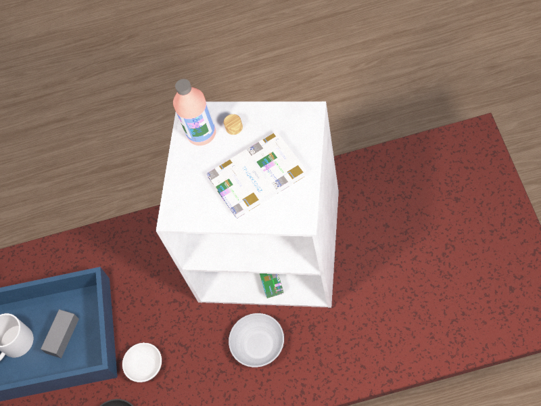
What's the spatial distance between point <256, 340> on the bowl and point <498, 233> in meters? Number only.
0.6
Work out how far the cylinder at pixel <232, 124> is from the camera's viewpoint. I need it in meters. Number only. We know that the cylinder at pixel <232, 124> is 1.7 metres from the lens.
1.7
